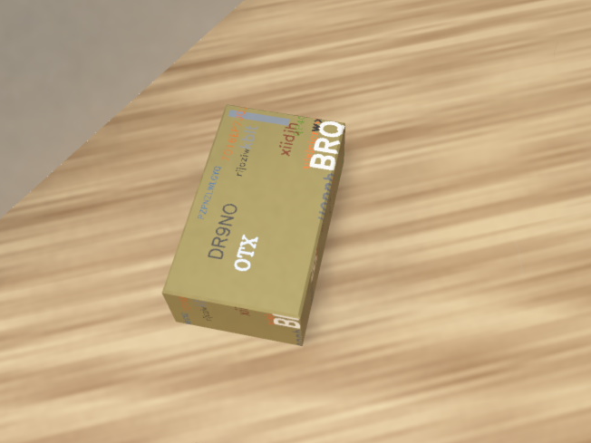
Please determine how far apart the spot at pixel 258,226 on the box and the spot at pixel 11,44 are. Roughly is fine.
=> 4 inches
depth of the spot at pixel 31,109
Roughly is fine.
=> 9 inches
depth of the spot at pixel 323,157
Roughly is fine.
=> 9 inches
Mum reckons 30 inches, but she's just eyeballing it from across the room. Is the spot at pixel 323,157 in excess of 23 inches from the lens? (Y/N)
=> N
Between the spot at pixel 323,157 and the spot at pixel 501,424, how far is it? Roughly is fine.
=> 4 inches
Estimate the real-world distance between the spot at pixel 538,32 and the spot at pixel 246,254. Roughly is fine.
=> 6 inches
